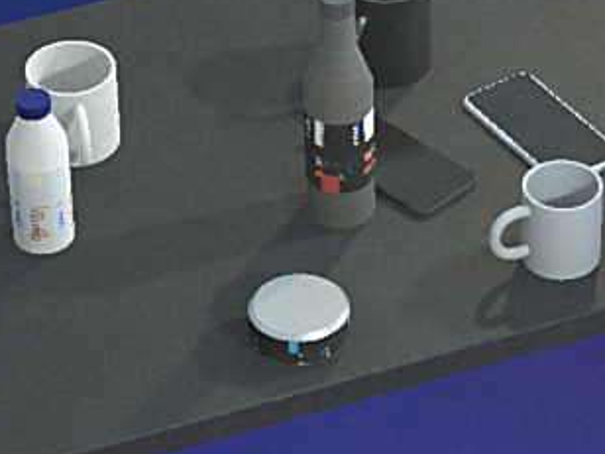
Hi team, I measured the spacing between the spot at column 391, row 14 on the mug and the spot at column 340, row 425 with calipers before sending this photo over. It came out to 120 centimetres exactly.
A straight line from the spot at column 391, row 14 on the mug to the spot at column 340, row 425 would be 120 centimetres long.
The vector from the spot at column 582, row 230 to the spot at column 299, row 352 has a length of 28 centimetres.
